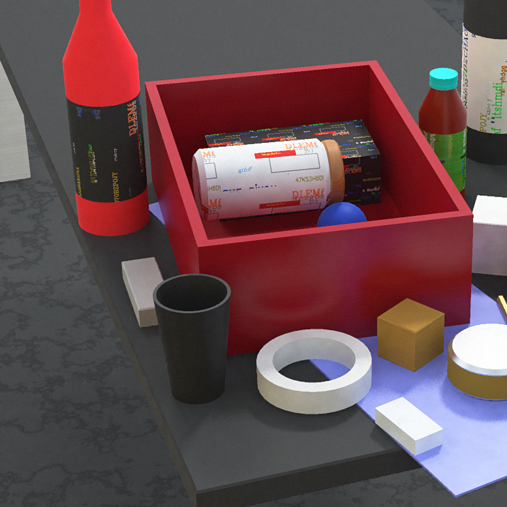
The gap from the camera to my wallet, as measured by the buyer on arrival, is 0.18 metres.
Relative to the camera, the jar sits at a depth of 1.7 metres.
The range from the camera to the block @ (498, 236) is 1.7 metres.
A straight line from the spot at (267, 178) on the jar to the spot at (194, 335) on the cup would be 0.3 metres long.
